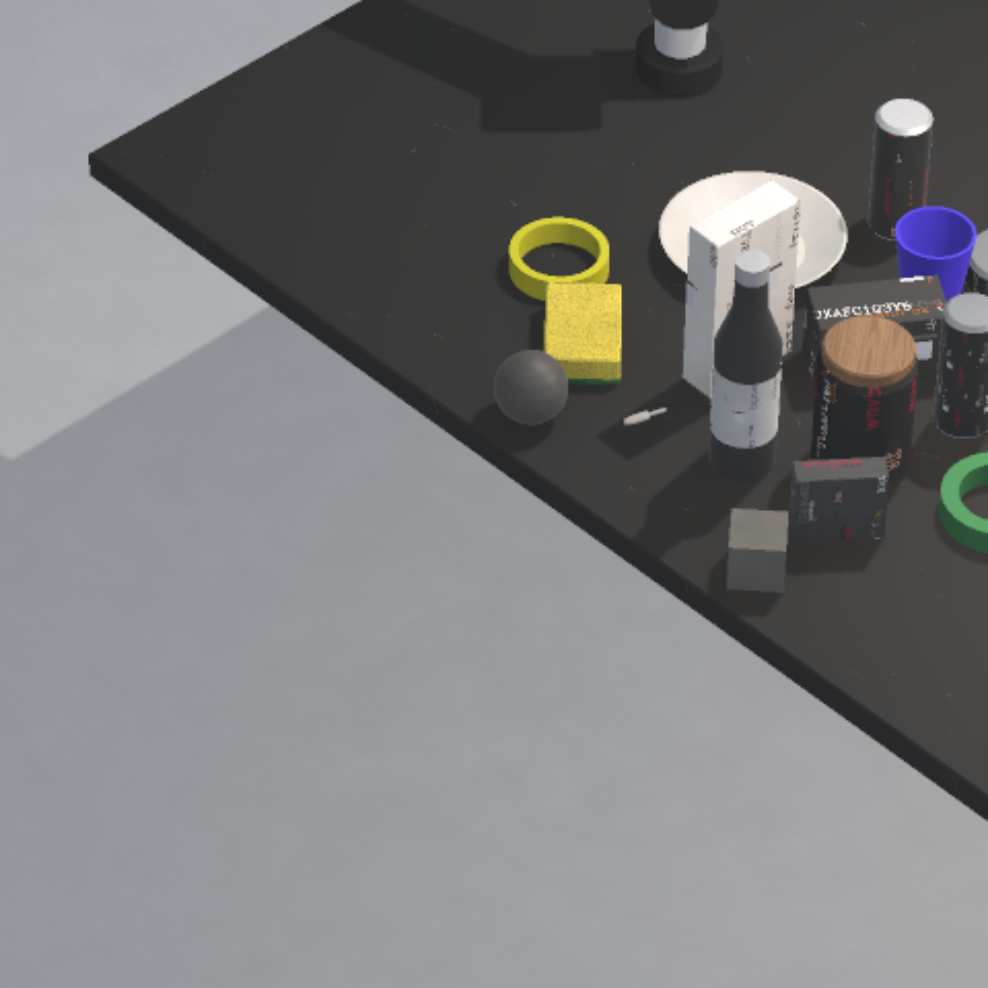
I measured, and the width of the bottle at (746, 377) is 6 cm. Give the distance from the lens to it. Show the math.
Actual span ≈ 6.0 cm (as stated)
Edges: (713, 363), (780, 367)
Span in pixels = √((780 − 713)² + (367 − 363)²) = 67 px
Focal length ≈ 5110 px
Depth = focal length × actual span / span in pixels = 5110 × 6.0 / 67 = 457.6 cm
